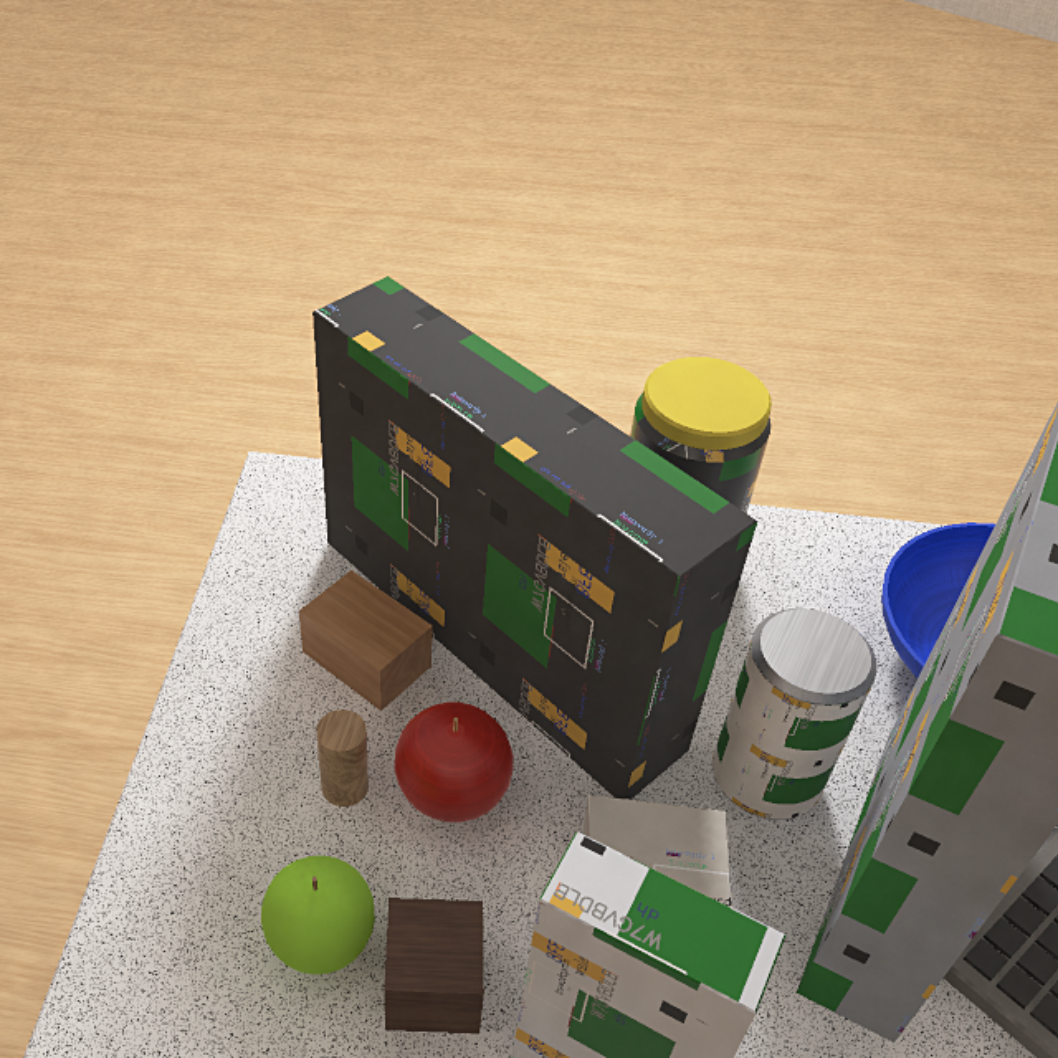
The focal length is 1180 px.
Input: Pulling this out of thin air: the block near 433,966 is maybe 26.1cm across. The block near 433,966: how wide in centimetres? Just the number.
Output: 4.9
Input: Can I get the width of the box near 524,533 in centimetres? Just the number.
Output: 29.5
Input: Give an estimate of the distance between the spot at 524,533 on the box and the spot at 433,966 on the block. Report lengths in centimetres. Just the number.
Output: 23
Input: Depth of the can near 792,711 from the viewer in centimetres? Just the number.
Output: 62.8
